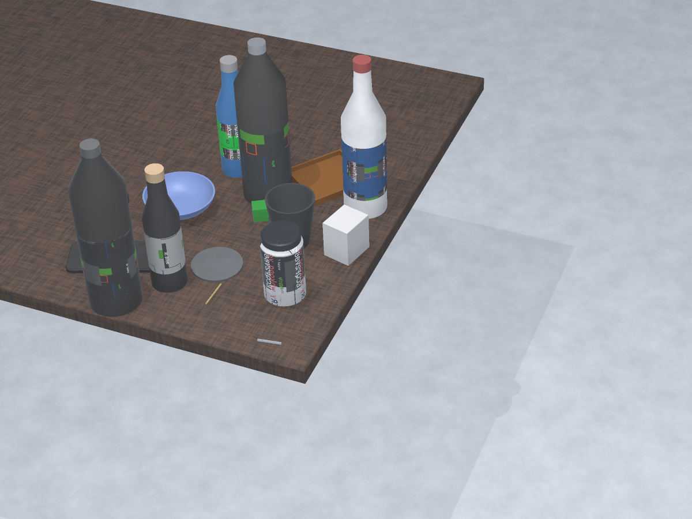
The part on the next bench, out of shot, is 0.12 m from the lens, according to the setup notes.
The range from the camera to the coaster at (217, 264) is 2.5 m.
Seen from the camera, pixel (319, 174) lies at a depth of 2.7 m.
